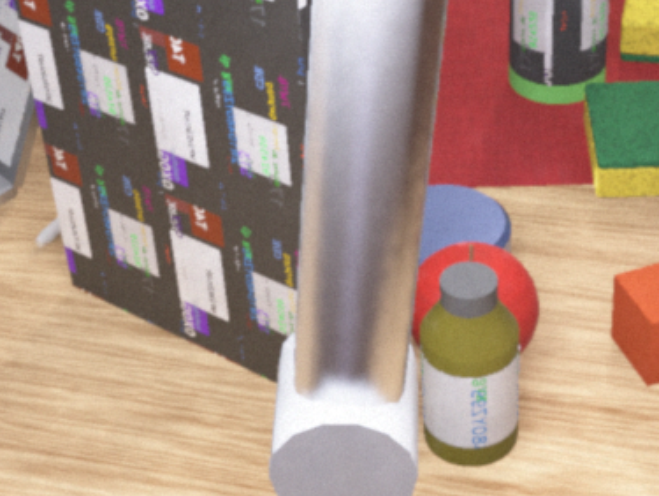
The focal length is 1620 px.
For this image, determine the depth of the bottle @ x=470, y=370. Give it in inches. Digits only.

33.1

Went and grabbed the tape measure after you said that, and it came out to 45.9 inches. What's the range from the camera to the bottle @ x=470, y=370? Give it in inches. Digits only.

45.9

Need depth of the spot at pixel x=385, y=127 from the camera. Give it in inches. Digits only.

32.9

